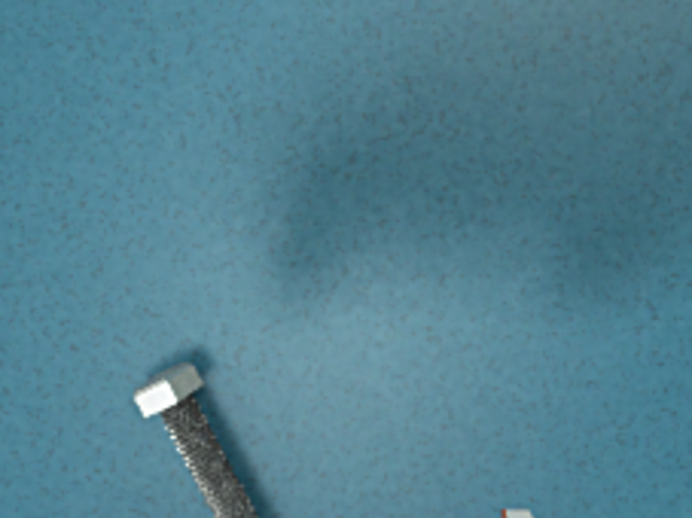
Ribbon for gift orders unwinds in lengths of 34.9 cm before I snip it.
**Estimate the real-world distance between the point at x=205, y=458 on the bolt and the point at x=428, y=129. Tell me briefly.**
approx 10.5 cm

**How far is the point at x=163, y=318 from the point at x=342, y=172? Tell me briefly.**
I'd say 6.4 cm.

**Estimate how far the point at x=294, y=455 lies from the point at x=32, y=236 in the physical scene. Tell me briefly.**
Approximately 9.2 cm.

